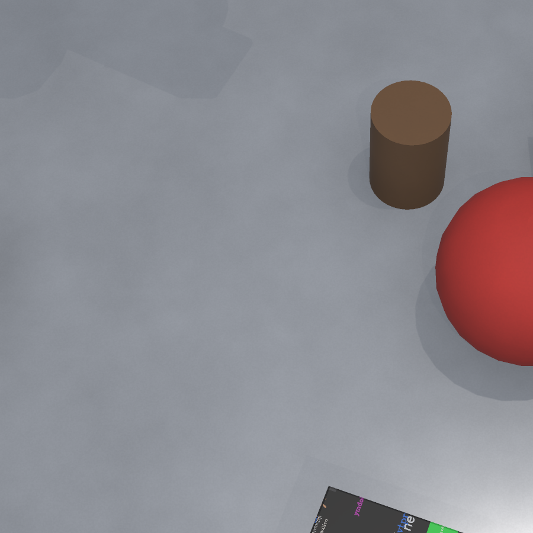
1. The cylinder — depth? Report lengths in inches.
21.4 inches
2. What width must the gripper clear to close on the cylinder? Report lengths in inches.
1.4 inches
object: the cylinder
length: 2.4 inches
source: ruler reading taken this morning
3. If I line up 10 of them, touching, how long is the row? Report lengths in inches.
24 inches
